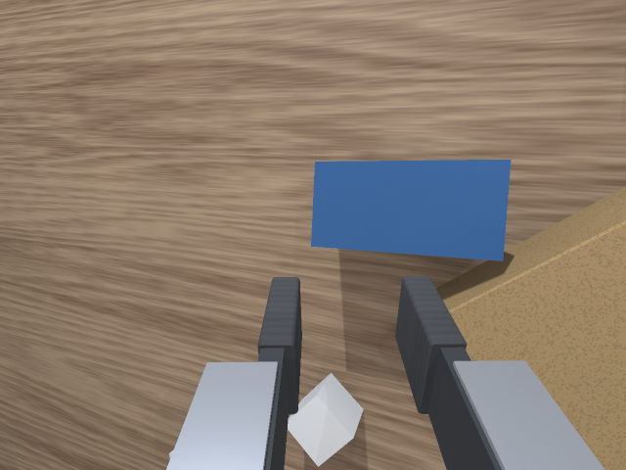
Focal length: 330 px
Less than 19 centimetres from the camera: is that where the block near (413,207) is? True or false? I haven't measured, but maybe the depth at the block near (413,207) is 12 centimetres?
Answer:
true
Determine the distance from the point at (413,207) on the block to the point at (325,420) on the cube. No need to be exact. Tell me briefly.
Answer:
Straight line: 12 centimetres.
